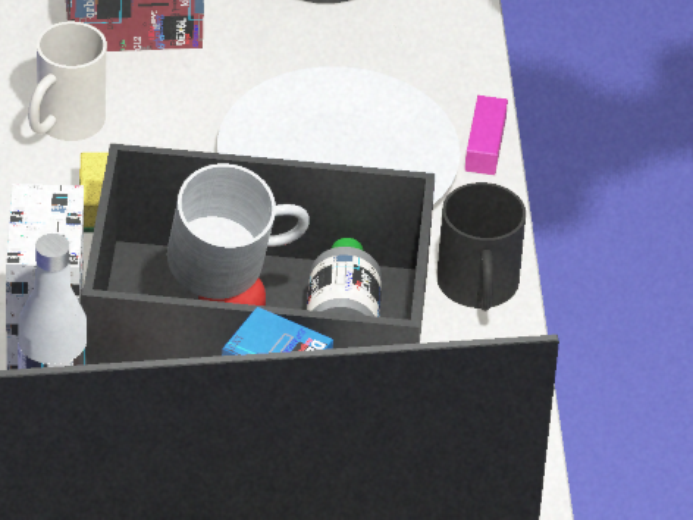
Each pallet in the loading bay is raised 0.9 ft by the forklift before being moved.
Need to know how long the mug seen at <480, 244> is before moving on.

0.4 ft

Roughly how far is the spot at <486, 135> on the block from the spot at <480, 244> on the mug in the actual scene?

0.7 ft

